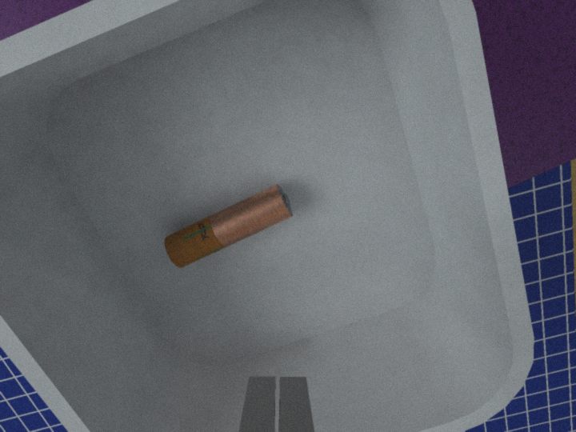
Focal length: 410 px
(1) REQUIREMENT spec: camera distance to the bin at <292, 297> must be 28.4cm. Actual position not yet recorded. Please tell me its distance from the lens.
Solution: Estimated at 24cm.
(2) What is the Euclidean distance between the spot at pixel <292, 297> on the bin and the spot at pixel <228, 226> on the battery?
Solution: roughly 6.5cm
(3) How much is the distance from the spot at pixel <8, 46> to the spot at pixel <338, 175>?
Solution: Roughly 14.6cm in a straight line.
